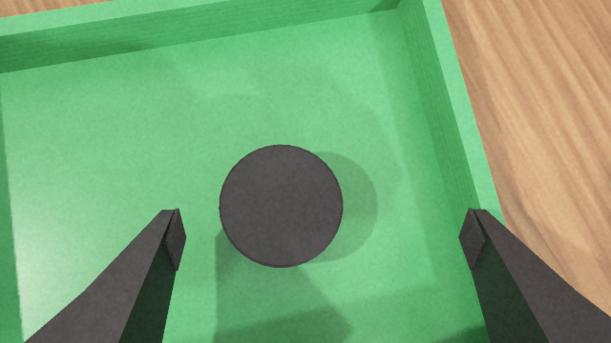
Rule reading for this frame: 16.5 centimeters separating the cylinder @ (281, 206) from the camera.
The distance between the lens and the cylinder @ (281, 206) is 16.5 centimeters.
